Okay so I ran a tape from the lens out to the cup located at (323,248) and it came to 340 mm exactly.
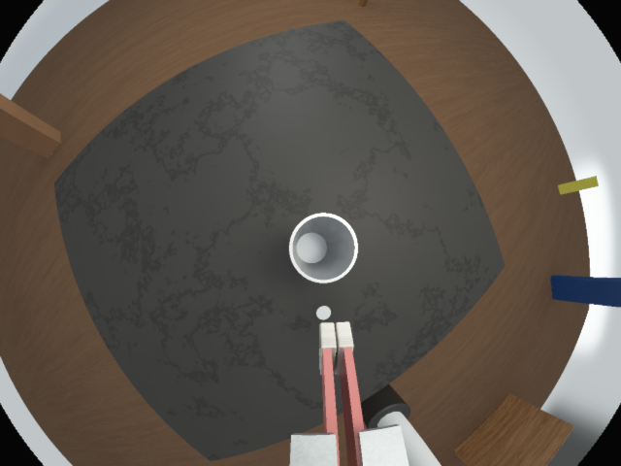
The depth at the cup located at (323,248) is 340 mm.
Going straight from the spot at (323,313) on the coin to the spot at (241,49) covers 557 mm.
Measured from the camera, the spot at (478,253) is 391 mm away.
